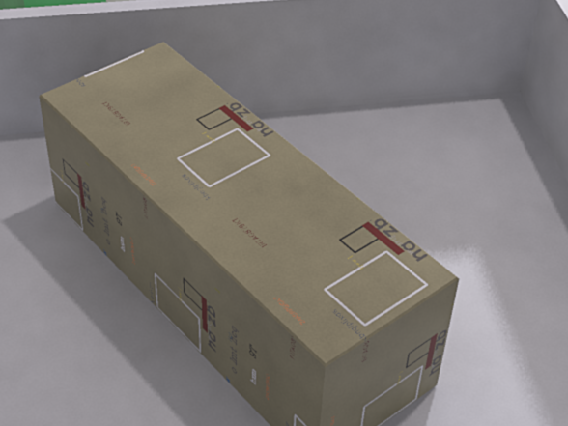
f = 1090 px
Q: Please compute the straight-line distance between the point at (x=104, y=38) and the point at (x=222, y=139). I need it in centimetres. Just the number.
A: 11
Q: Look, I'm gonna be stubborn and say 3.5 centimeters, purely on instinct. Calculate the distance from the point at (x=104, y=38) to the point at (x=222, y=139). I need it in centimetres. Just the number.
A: 11
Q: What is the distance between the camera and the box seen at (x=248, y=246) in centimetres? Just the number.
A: 42.5
